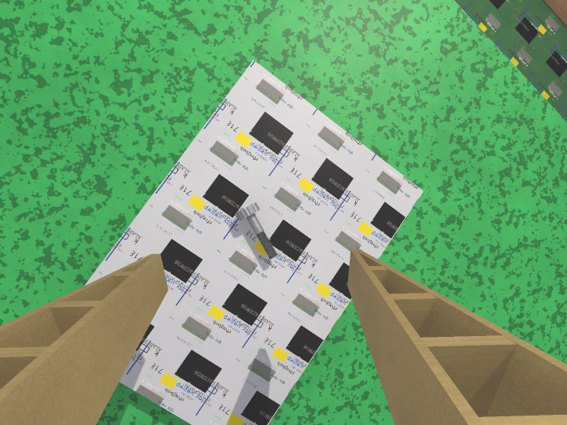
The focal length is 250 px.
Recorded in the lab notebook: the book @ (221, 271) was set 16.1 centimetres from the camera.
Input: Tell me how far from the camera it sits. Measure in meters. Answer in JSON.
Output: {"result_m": 0.161}
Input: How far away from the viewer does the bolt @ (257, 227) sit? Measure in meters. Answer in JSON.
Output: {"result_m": 0.153}
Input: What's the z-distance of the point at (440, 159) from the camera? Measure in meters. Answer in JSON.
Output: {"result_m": 0.202}
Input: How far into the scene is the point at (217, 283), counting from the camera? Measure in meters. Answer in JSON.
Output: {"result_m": 0.161}
